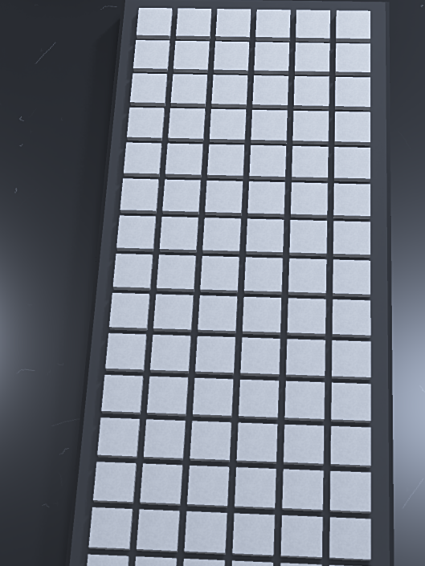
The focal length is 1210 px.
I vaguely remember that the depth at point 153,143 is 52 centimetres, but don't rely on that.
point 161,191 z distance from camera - 55 centimetres
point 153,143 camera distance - 56 centimetres
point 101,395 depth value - 51 centimetres
